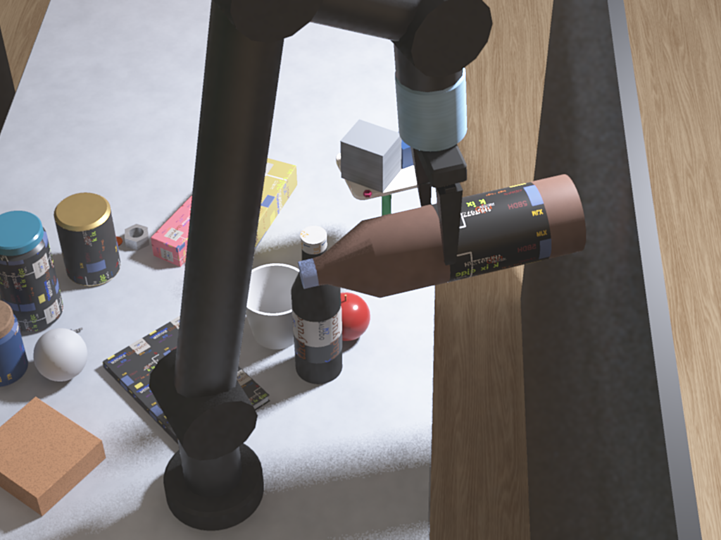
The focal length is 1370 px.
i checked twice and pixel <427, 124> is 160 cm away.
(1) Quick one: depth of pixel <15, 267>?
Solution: 202 cm
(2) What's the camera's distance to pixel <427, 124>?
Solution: 160 cm
